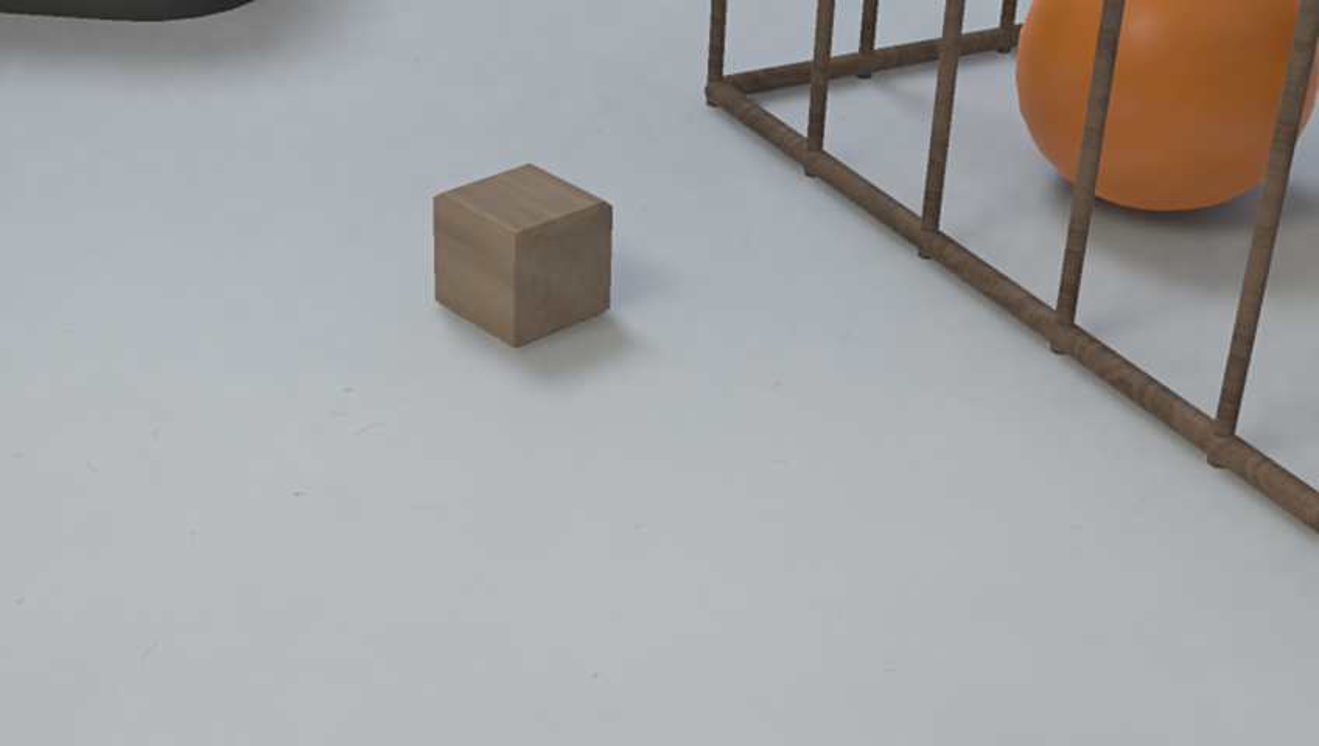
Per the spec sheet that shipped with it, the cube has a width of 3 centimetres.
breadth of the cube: 3 centimetres
